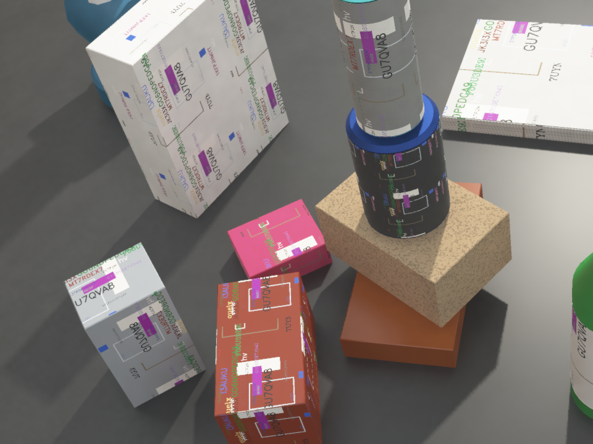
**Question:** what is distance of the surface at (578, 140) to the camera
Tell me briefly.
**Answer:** Roughly 37.8 in.

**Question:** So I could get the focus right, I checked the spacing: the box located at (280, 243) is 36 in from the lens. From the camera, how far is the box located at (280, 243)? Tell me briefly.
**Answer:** No need to estimate: it's 36 in.

